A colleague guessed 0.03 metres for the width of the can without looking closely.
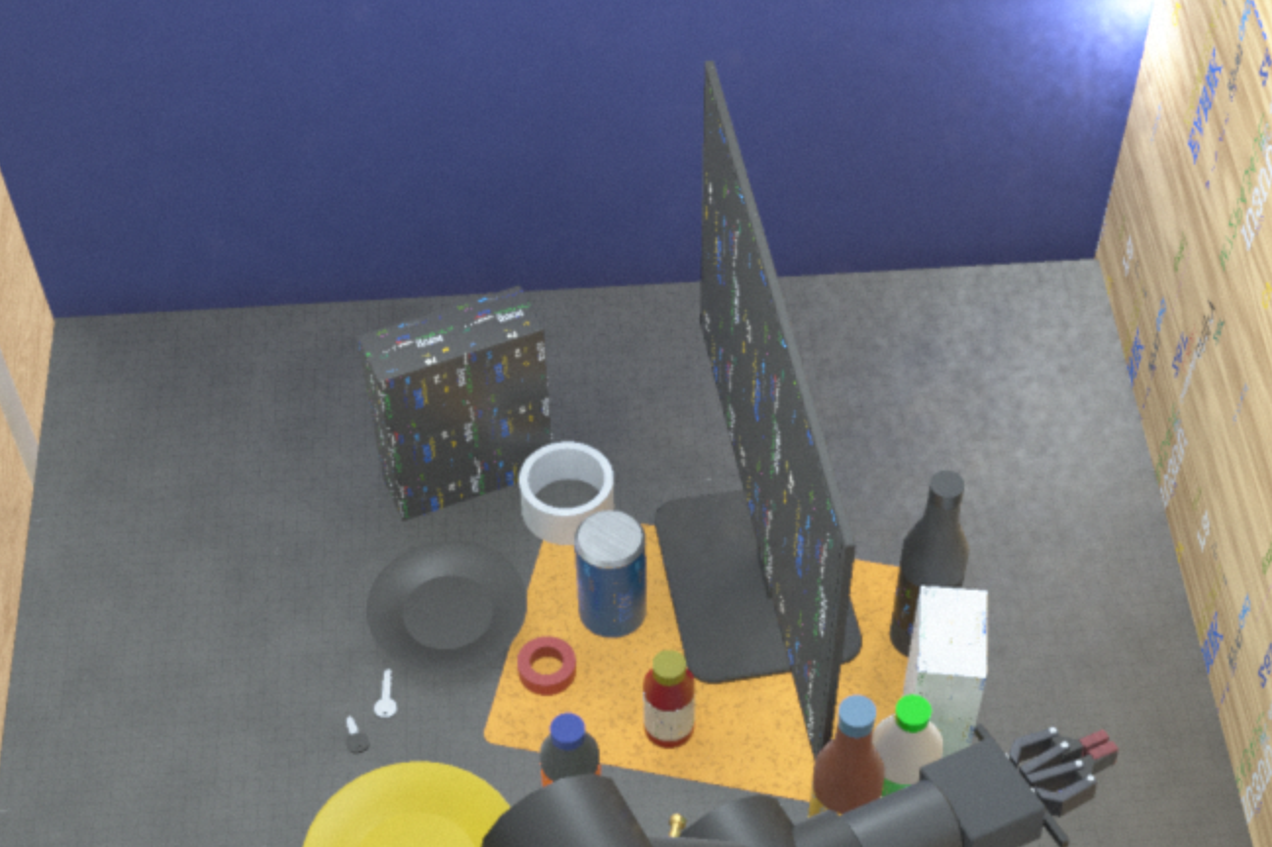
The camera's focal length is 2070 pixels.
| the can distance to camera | 1.89 metres |
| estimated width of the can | 0.06 metres |
